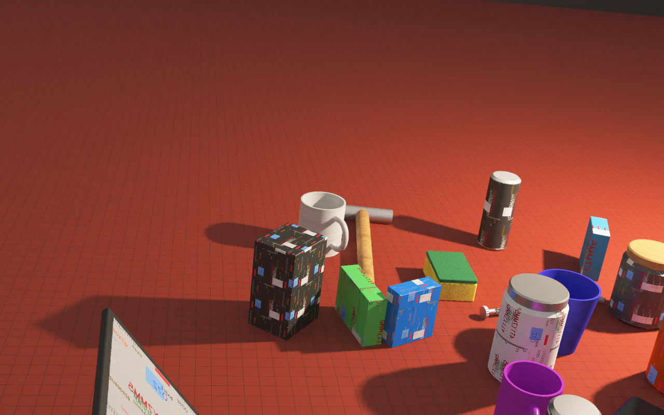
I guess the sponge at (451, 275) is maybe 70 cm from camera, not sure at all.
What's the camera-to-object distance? 124.2 cm
